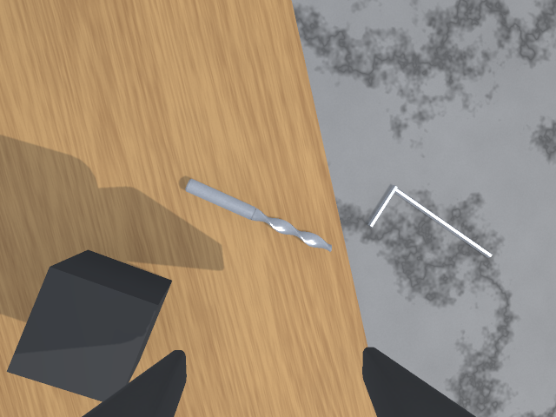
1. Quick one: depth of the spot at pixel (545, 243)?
22 centimetres
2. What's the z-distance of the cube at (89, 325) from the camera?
15 centimetres
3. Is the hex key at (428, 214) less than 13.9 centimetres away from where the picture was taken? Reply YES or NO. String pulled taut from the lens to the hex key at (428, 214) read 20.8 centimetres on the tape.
NO
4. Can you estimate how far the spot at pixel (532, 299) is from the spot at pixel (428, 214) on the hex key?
8 centimetres
